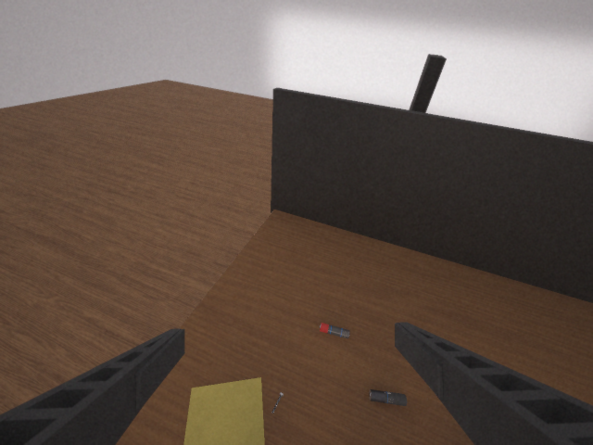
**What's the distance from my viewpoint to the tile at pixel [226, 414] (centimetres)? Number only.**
32.7

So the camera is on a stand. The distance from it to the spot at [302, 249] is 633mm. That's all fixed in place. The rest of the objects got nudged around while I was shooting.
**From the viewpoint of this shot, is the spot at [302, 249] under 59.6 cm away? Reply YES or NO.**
NO

